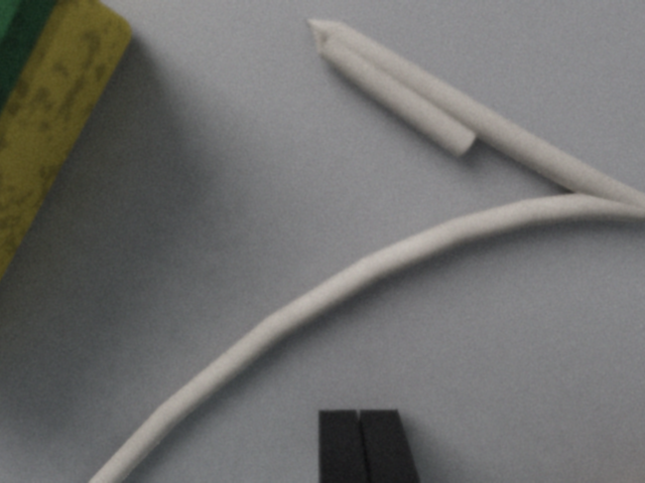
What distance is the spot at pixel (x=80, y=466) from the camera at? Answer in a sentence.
Seen from the camera, the spot at pixel (x=80, y=466) lies at a depth of 10.8cm.
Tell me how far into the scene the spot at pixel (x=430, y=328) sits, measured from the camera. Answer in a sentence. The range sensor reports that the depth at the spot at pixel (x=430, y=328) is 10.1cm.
The camera sees the spot at pixel (x=430, y=328) at a depth of 10.1cm.
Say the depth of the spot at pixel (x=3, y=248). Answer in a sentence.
The spot at pixel (x=3, y=248) sits 8.8cm from the camera.
